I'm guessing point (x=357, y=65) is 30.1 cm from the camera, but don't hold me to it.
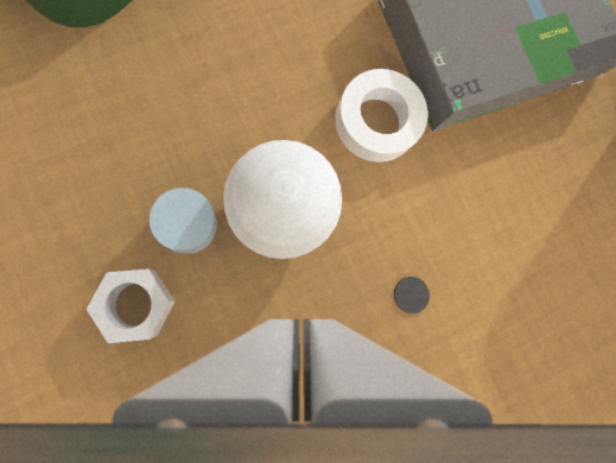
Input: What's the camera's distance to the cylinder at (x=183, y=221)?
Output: 25.4 cm, roughly.
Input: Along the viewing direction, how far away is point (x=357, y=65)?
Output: That's 30.8 cm.
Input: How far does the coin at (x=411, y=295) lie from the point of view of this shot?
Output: I'd estimate 28.9 cm.
